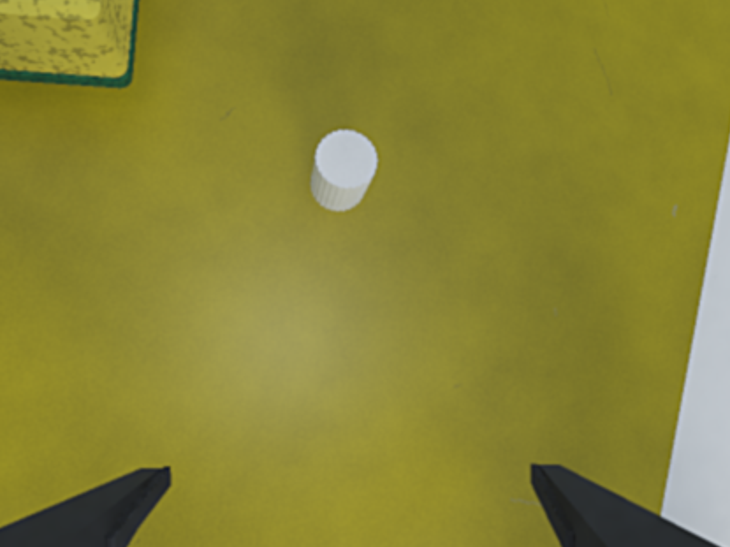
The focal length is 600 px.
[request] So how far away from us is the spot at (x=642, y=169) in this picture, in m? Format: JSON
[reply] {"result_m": 0.201}
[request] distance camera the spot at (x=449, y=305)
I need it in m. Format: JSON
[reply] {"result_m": 0.183}
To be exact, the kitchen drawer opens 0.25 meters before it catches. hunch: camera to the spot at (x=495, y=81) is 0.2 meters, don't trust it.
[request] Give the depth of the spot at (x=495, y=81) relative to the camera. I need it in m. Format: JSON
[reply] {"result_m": 0.198}
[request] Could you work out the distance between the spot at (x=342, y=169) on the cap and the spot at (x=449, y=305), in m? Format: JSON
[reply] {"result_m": 0.054}
